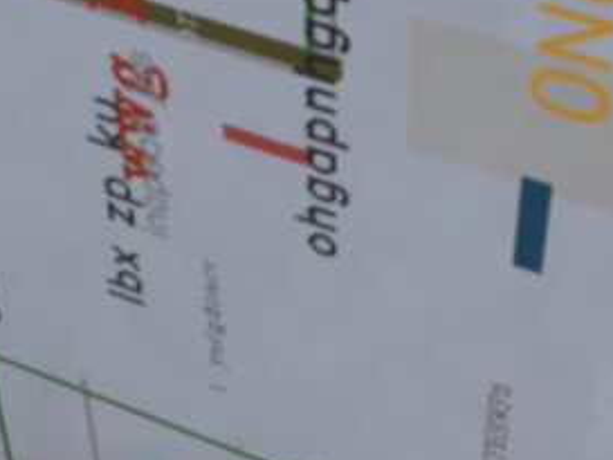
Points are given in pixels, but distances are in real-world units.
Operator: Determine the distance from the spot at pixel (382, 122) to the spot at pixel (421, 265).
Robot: 20 millimetres
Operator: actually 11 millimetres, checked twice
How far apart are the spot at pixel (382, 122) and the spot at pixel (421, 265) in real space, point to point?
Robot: 11 millimetres
